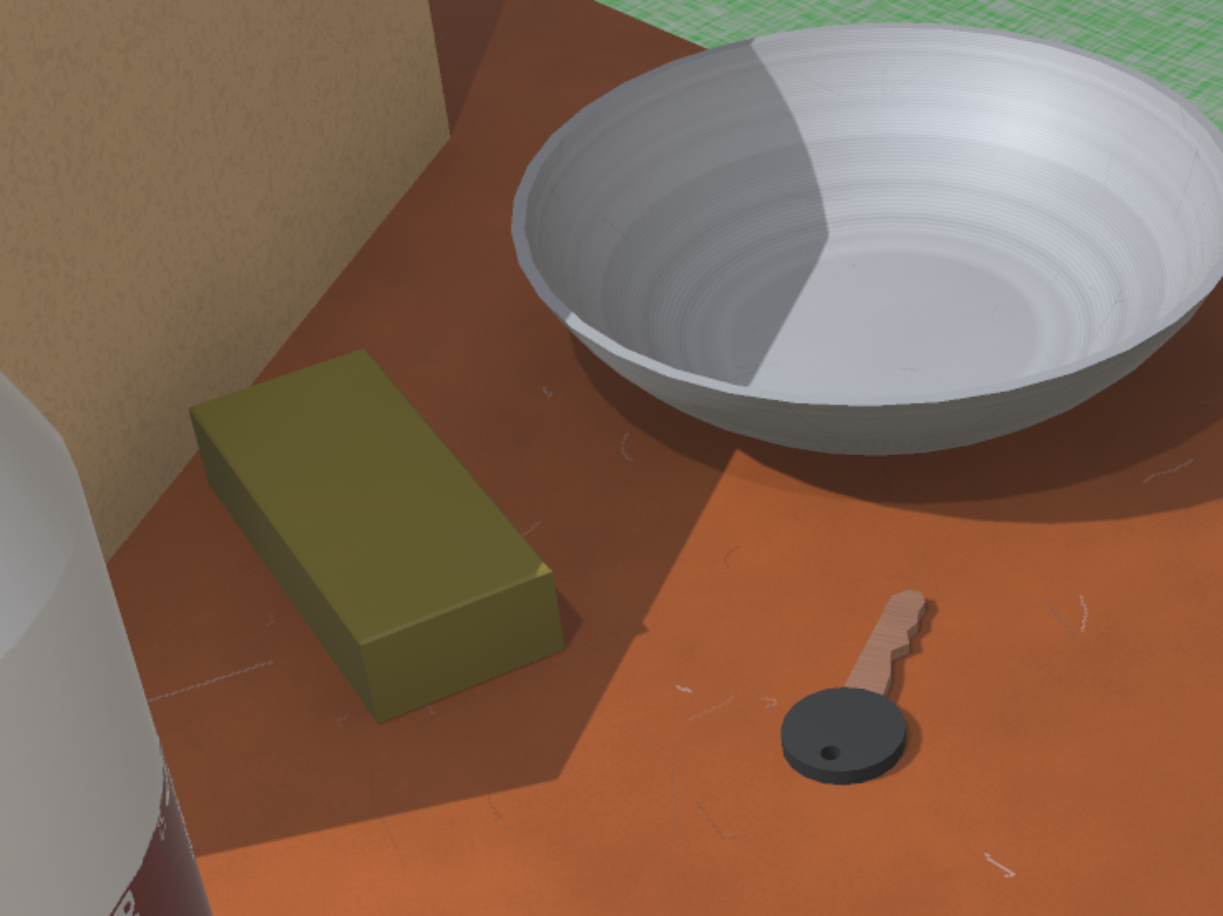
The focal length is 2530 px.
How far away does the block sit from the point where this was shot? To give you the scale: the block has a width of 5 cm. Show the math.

True span = 5.0 cm (your figure)
Edge pixels: (285, 593), (464, 467)
Span in pixels = sqrt((464 - 285)**2 + (593 - 467)**2) = 219 px
Distance from the camera = focal length * true span / span in pixels = 2530 * 5.0 / 219 = 57.8 cm
